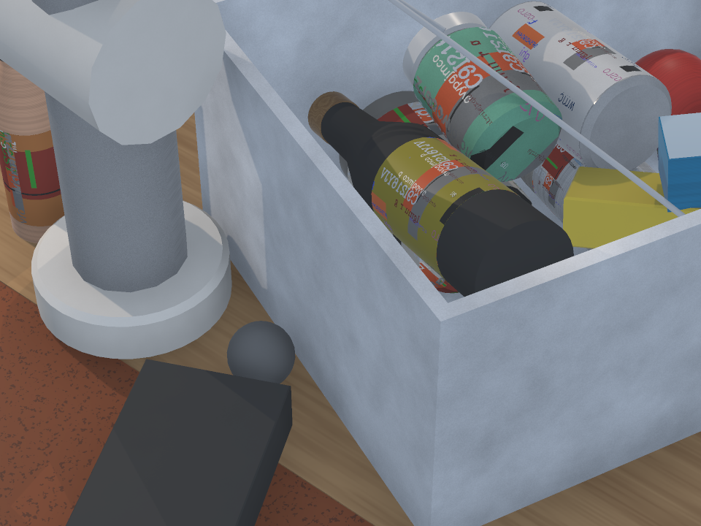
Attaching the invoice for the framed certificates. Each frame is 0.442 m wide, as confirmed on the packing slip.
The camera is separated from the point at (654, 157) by 1.102 m.
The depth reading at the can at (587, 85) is 0.942 m.
